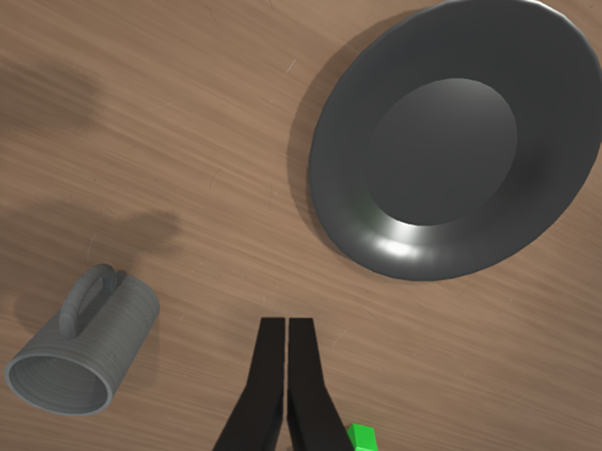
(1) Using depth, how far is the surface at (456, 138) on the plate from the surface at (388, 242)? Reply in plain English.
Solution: In the real scene, the surface at (456, 138) on the plate and the surface at (388, 242) are separated by 9cm, point to point.
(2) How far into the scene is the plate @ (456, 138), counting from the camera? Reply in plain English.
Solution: The depth of the plate @ (456, 138) is 21.5cm.
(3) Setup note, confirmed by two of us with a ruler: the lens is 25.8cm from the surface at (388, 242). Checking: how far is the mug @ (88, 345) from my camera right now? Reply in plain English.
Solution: Along the camera's viewing axis, the mug @ (88, 345) is 22.2cm out.
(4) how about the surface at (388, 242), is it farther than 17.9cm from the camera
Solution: yes
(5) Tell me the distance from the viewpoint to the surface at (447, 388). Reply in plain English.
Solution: Relative to the camera, the surface at (447, 388) sits at a depth of 37.2cm.
